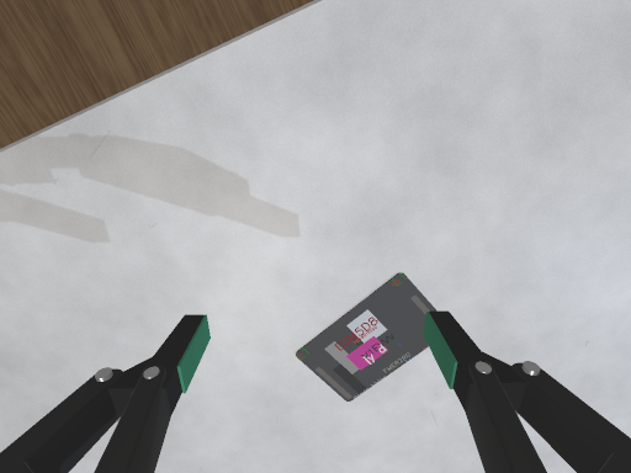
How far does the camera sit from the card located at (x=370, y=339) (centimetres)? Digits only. 19.9
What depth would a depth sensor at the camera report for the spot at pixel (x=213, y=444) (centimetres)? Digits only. 22.5
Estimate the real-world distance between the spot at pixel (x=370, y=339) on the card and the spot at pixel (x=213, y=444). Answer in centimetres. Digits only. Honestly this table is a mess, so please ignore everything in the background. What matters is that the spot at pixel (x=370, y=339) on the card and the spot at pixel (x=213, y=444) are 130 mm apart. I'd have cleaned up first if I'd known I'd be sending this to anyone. 13
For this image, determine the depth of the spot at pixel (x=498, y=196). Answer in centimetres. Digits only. 16.4
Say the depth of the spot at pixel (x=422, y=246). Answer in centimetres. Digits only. 17.2
